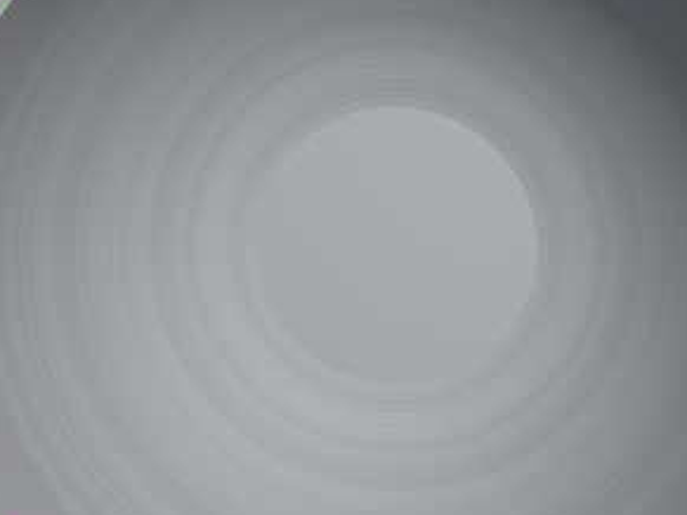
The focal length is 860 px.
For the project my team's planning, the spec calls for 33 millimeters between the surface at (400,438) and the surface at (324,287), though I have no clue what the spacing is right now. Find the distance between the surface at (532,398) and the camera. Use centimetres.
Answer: 23.5
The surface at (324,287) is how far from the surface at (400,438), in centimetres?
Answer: 4.7
